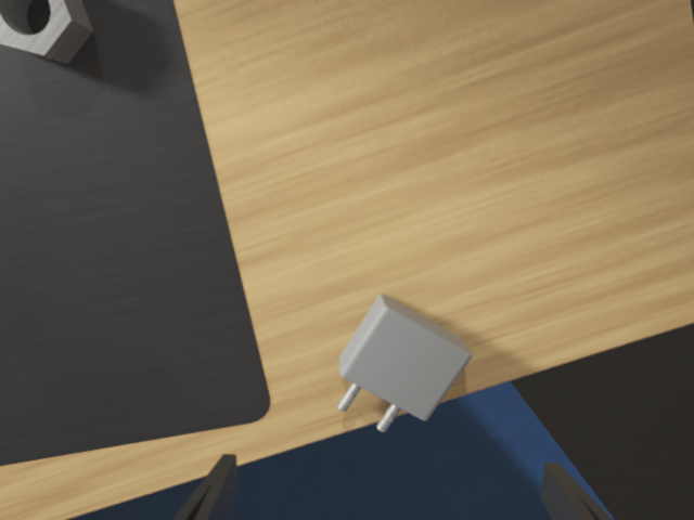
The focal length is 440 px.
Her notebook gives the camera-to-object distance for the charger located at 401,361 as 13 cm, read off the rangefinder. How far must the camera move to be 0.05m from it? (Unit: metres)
0.08
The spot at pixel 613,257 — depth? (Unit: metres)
0.138
